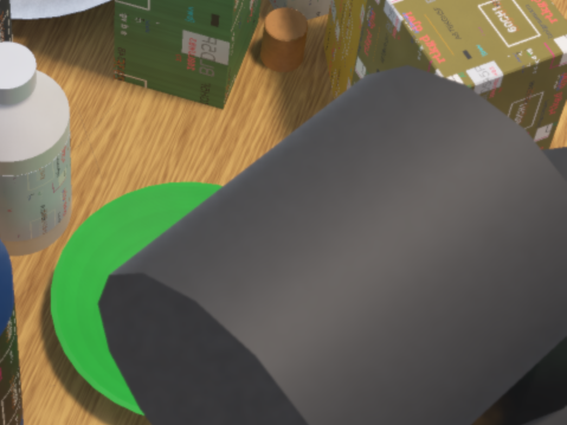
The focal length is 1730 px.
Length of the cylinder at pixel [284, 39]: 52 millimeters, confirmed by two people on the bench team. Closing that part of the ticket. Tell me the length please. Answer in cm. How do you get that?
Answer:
Physical span = 5.2 cm (from the question)
So the length is 5.2 cm.
